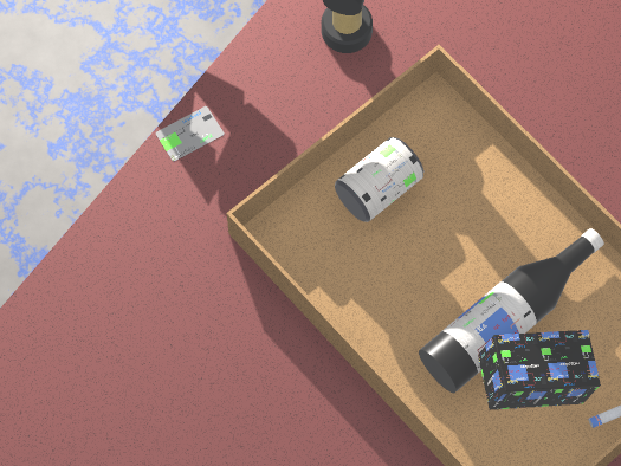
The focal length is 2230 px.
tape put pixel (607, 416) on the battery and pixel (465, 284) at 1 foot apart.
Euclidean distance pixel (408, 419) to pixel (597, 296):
1.2 feet
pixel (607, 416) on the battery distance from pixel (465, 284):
1 foot
